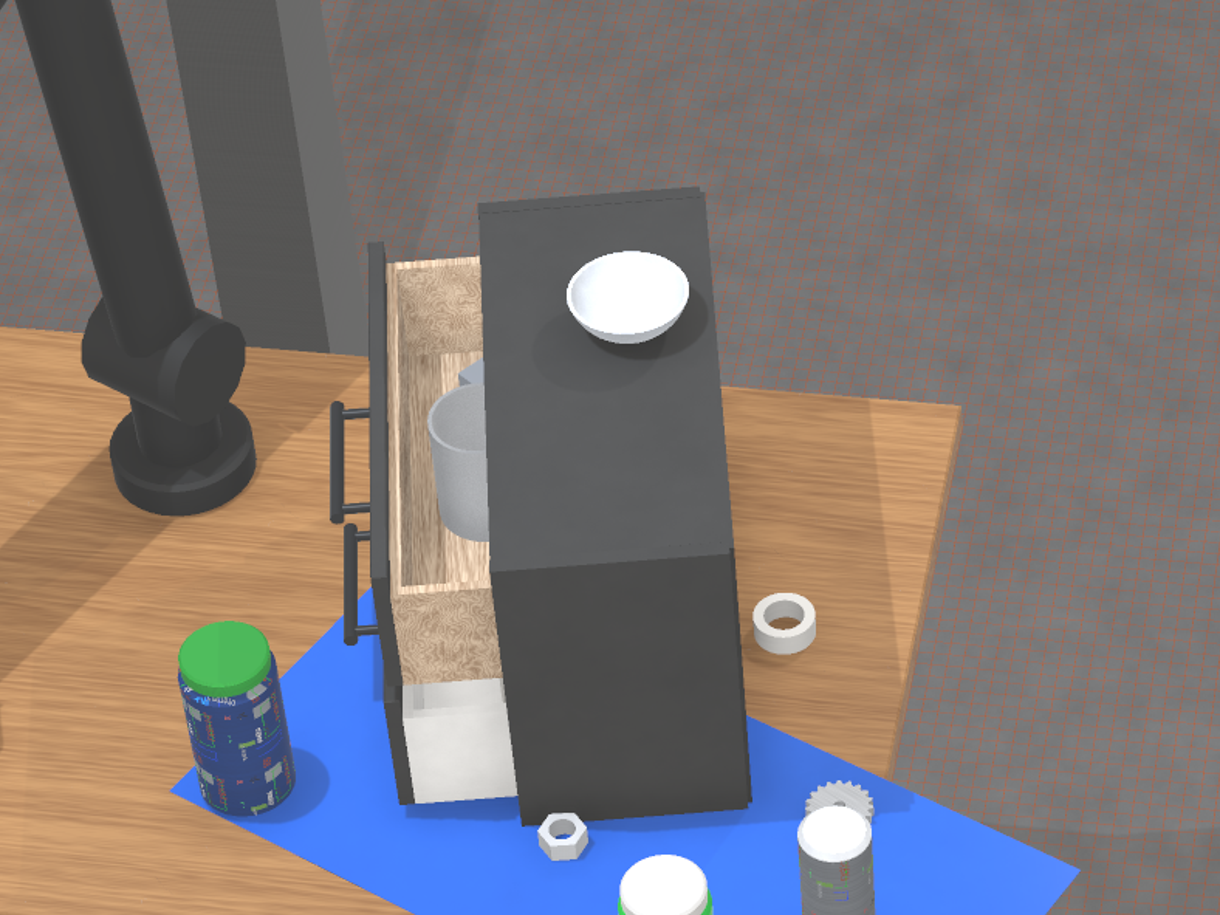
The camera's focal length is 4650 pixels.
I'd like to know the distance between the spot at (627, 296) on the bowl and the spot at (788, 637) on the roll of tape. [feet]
1ft

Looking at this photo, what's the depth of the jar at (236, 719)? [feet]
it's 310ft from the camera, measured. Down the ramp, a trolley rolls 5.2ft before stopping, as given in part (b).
I think there's been a mix-up: it looks like 11.3ft, not 310ft.

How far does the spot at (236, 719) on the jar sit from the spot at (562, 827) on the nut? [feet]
0.8ft

